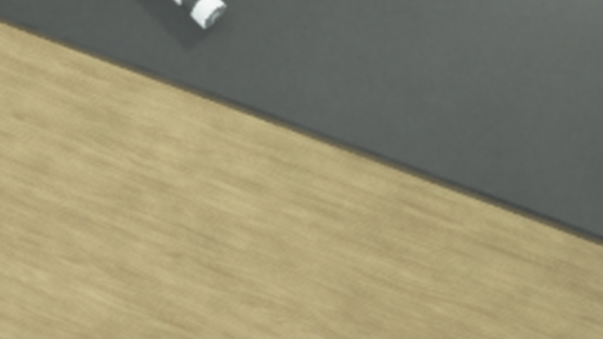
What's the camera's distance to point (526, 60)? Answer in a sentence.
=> Point (526, 60) is at a depth of 325 mm.
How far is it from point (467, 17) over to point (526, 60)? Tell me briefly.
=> Straight-line distance, point (467, 17) to point (526, 60): 33 mm.
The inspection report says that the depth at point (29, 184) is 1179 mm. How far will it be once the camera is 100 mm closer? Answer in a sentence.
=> That would be 1079 mm.
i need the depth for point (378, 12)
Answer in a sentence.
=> The depth at point (378, 12) is 332 mm.
